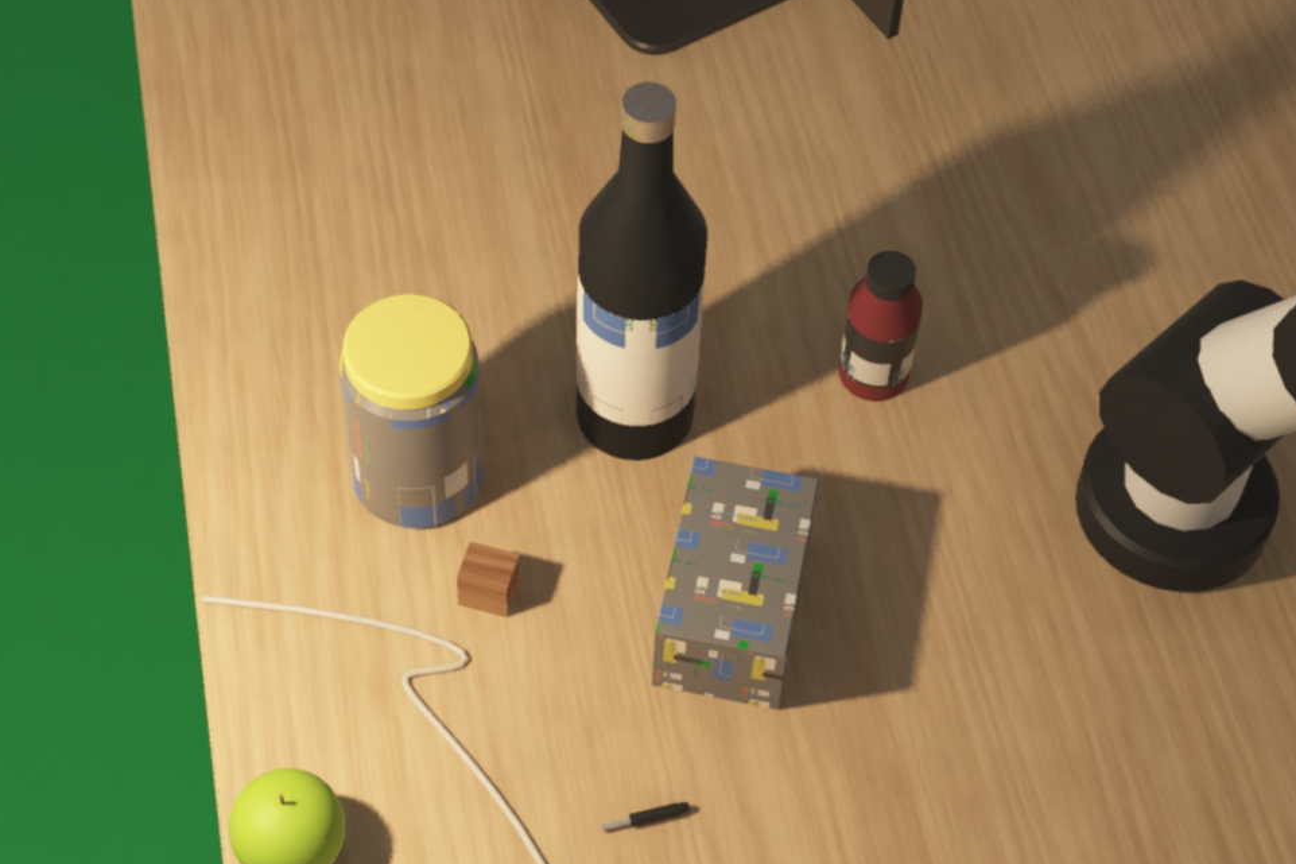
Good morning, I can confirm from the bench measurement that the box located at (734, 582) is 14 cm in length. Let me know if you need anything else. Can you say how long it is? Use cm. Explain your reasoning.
True size ≈ 14.0 cm (given)
No estimate is needed, so the answer is 14.0 cm.
